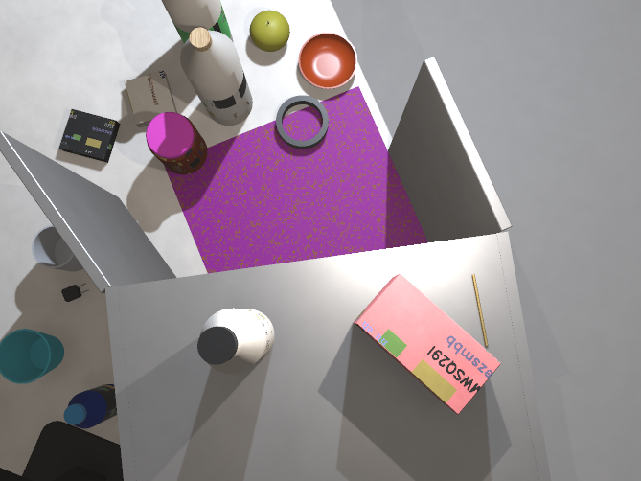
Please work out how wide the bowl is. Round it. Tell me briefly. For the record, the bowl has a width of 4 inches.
4 inches wide.
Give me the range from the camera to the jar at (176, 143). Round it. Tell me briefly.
It's 42 inches away.
